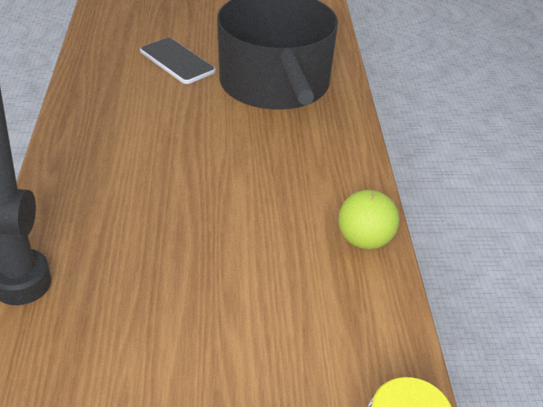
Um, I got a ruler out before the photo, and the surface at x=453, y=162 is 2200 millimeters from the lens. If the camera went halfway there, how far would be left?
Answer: That comes to 1100 millimeters.
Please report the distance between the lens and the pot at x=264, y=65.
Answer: It's 1135 millimeters away.
